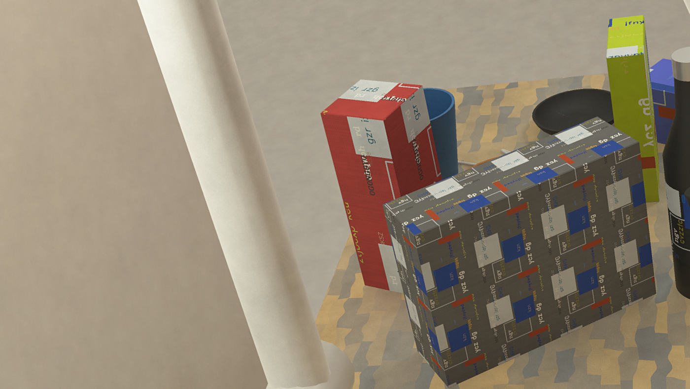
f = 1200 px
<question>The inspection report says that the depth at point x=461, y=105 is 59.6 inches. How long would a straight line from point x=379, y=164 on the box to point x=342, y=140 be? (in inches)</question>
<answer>about 1.7 inches</answer>
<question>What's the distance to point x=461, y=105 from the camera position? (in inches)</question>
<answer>59.6 inches</answer>
